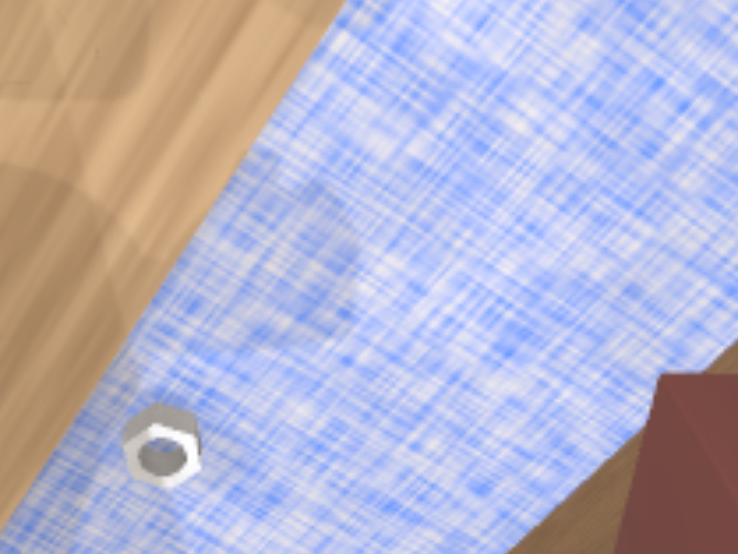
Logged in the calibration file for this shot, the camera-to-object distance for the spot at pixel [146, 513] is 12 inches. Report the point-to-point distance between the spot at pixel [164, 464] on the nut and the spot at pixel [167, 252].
2.3 inches
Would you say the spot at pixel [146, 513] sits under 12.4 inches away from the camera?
yes
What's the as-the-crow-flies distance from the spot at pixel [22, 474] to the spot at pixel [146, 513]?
1.4 inches
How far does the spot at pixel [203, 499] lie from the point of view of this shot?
12 inches from the camera.
